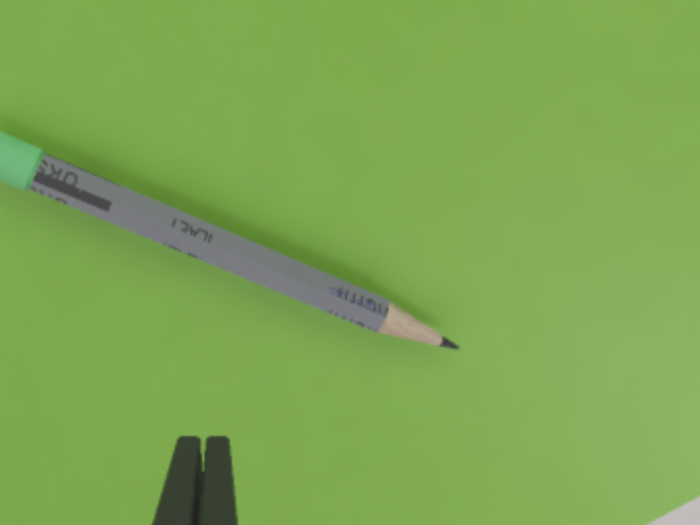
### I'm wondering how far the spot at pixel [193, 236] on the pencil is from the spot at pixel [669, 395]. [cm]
14.9 cm

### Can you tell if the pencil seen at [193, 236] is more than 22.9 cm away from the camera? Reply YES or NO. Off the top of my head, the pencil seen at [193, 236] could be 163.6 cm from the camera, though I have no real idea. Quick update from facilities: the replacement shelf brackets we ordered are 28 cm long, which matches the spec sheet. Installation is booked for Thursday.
NO

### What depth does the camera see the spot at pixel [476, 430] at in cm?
23.2 cm

